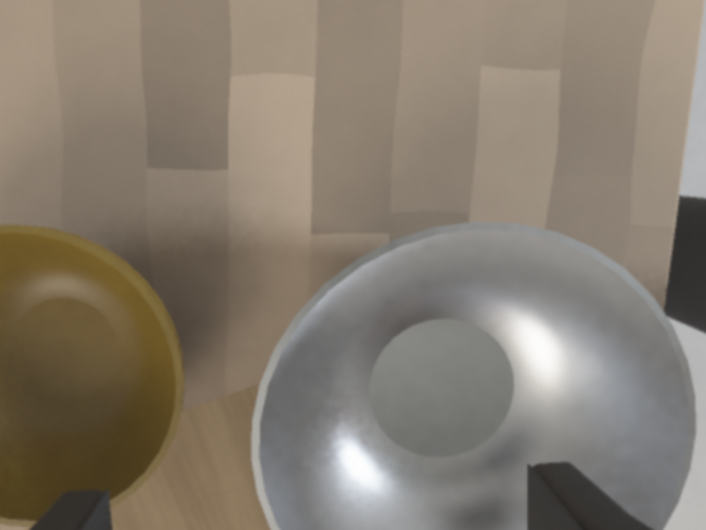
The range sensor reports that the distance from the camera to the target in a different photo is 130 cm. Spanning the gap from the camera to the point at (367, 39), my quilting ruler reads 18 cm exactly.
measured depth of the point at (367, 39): 18 cm.
